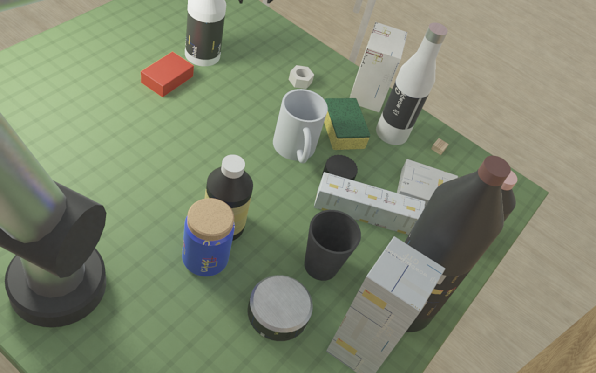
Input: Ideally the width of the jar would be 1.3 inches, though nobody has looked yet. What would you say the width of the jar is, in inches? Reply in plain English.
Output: It measures about 2.5 inches.
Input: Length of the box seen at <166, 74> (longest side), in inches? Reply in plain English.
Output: I'd put the box seen at <166, 74> at 3.3 inches.
